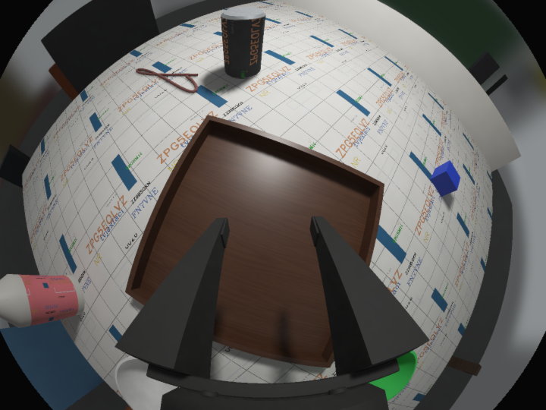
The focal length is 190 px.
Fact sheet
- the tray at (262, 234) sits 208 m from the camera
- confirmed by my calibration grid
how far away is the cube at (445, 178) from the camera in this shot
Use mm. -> ~235 mm
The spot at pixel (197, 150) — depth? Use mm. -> ~223 mm
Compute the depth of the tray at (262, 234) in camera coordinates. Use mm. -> 208 m can't be right. It looks like about 208 mm.
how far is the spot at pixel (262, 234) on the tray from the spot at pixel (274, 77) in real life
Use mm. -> ~274 mm
